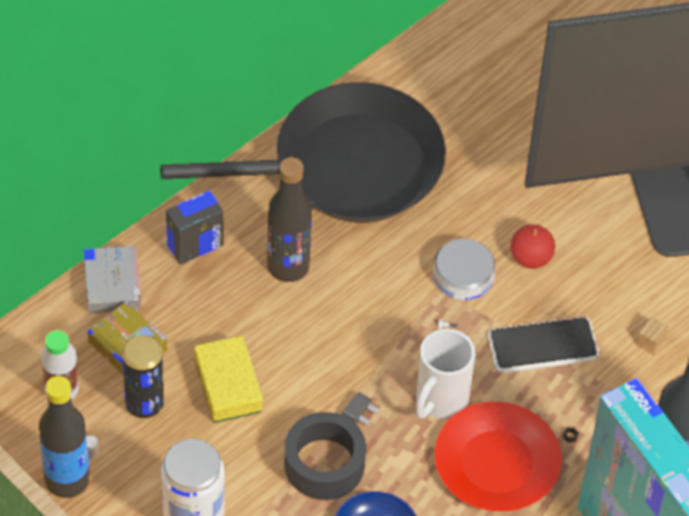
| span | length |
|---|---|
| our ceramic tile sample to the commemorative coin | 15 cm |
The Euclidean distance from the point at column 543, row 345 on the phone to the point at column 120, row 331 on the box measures 58 cm.
